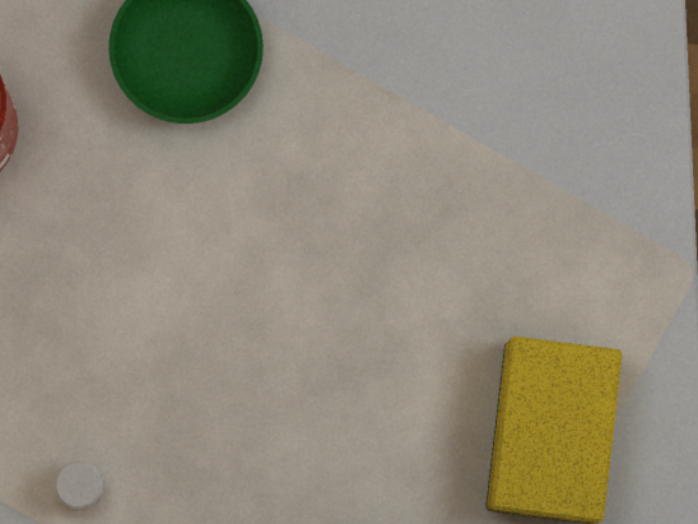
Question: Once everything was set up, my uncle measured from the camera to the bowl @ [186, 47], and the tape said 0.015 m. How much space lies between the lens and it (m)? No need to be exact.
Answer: 0.015 m can't be right. It looks like about 1.7 m.

